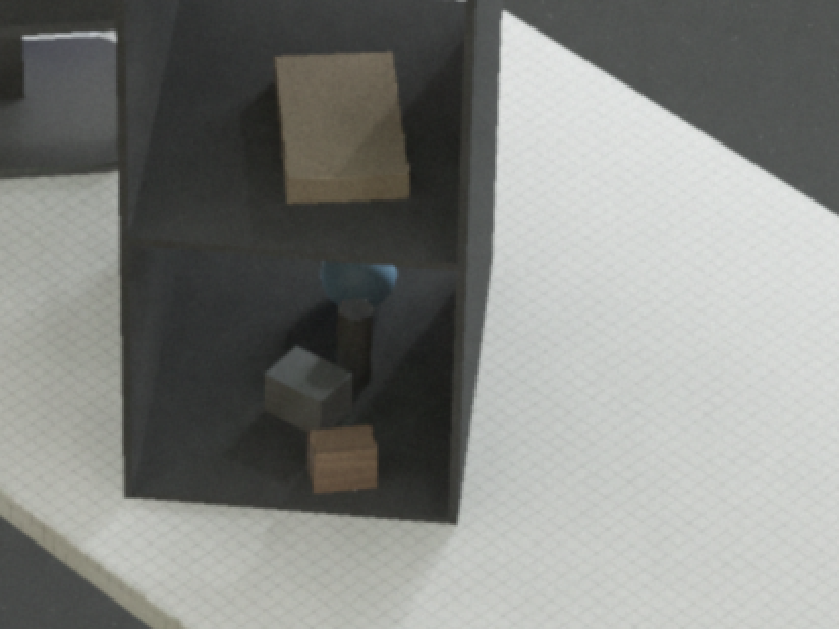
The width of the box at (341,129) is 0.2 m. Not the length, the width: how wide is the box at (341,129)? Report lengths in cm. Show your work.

Real size = 20.0 cm (your figure)
No estimate is needed, so the answer is 20.0 cm.
